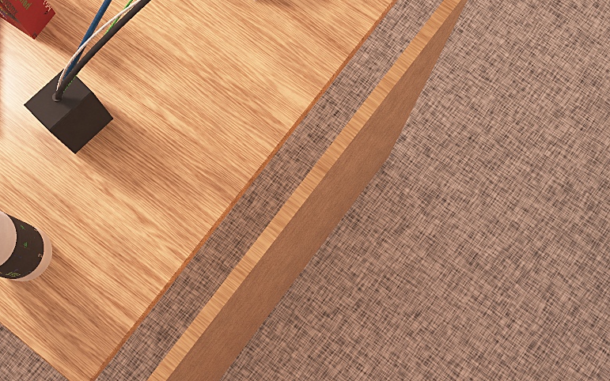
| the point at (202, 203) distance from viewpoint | 117.4 centimetres |
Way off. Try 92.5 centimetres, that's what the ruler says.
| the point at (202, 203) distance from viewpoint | 92.5 centimetres |
